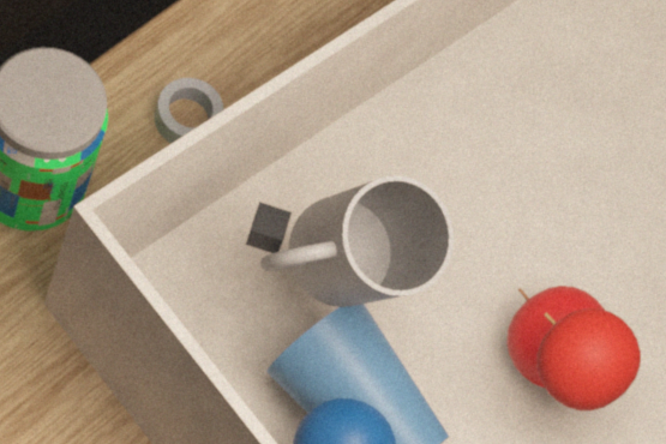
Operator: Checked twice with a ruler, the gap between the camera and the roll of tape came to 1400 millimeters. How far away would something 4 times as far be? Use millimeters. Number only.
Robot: 5600
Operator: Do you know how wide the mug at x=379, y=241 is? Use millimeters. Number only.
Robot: 75
